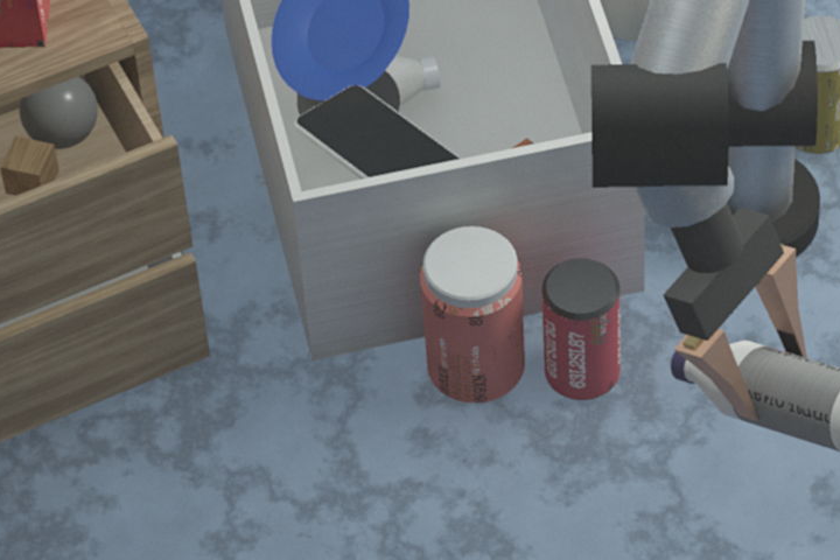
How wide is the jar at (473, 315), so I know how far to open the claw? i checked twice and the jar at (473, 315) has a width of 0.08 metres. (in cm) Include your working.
True size = 8.0 cm (from the question)
There's nothing to calculate: the width is 8.0 cm.
